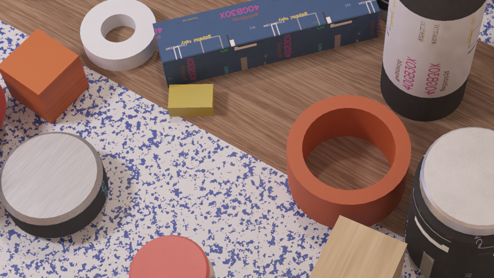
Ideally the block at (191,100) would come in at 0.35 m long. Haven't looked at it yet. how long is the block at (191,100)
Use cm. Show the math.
Depth: about 86.4 cm
Edges: (168, 100), (213, 99)
Size in the image = sqrt((213 - 168)^2 + (100 - 99)^2) = 45 px
Focal length: about 990 px
Actual size = depth * size in the image / focal length = 86.4 * 45 / 990 = 3.9 cm
